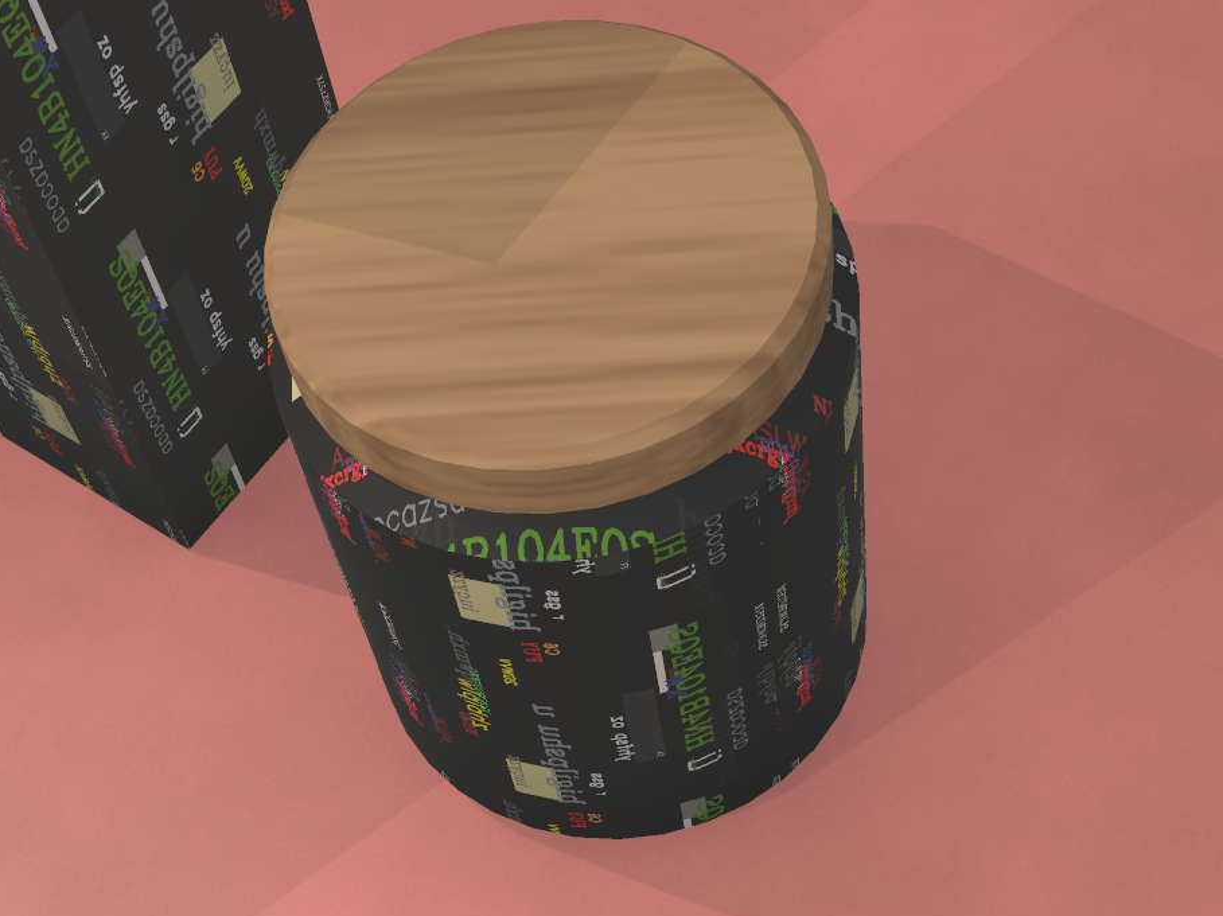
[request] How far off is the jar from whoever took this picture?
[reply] About 31.9 centimeters.
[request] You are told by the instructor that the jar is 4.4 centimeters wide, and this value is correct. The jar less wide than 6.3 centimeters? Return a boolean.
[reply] True
